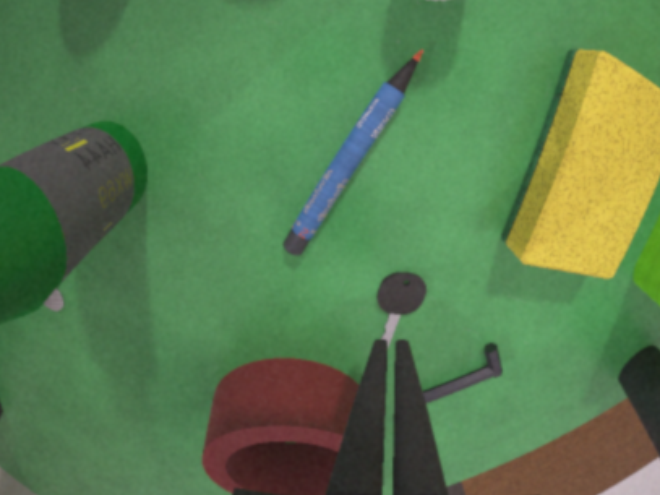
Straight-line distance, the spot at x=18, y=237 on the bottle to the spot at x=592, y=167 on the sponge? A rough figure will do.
8 inches
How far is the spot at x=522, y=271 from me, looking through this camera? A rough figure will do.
7 inches
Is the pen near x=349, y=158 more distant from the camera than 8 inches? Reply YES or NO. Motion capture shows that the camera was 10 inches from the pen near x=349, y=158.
YES
